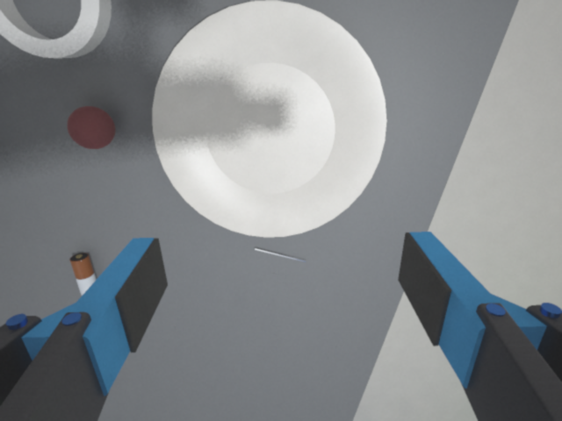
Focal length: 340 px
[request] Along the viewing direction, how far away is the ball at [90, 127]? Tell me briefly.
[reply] The depth at the ball at [90, 127] is 12.7in.
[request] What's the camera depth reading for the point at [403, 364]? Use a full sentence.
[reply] The point at [403, 364] has a depth from the camera of 59.7in.
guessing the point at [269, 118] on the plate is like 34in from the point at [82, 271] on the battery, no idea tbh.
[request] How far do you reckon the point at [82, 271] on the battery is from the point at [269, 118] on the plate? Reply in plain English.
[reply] Straight-line distance, the point at [82, 271] on the battery to the point at [269, 118] on the plate: 11.6in.
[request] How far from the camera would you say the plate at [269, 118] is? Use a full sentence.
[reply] Relative to the camera, the plate at [269, 118] sits at a depth of 14.1in.
